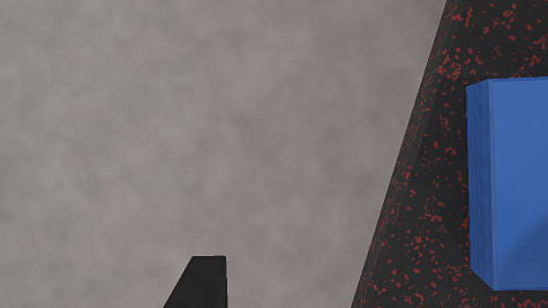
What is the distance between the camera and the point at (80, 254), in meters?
Roughly 0.899m.
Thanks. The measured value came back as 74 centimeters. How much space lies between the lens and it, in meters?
You said it's 0.74m.
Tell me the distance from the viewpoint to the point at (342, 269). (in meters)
It's 0.708m away.
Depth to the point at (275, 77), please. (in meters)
Depth: 0.708m.
